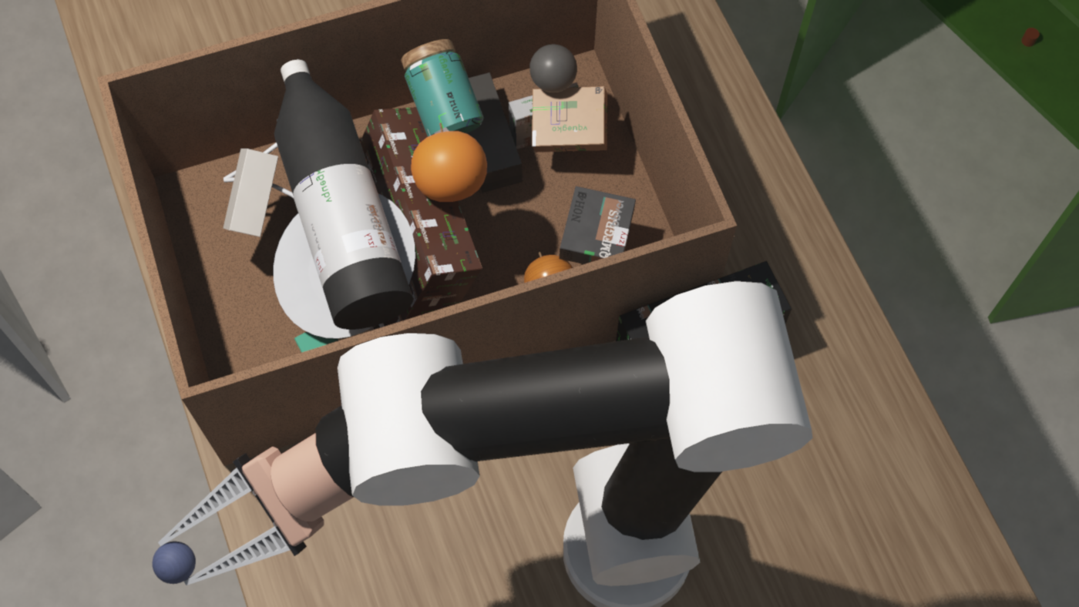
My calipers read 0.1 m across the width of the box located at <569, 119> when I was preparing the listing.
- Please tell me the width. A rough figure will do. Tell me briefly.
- 0.1 m wide.
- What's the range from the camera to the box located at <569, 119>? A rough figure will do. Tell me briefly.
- The depth is 2 m.
